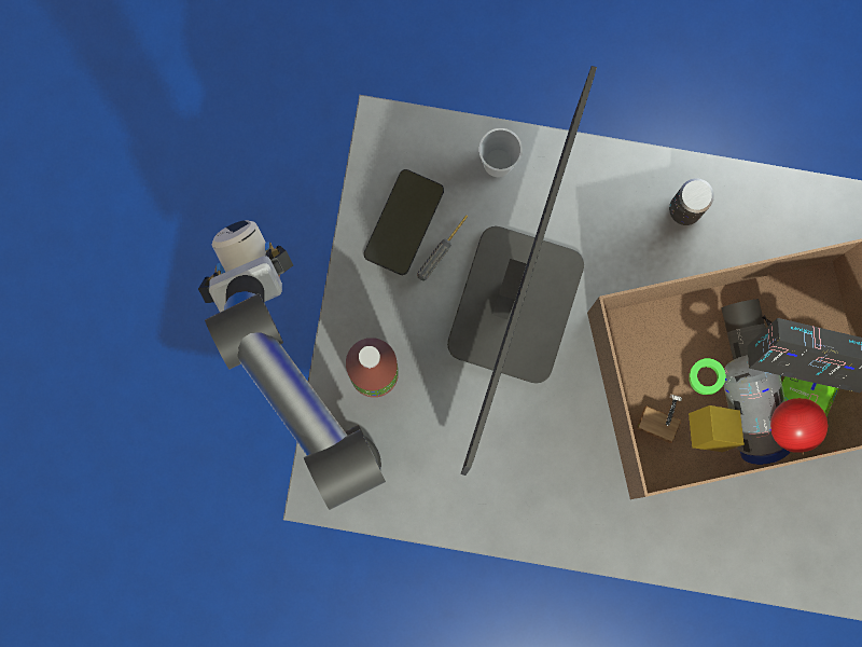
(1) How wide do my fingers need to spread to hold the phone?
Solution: 0.07 meters
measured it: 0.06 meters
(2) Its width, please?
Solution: 0.06 meters
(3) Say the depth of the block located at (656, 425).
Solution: 2.6 meters
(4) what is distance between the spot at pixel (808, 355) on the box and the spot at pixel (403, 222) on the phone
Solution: 0.56 meters
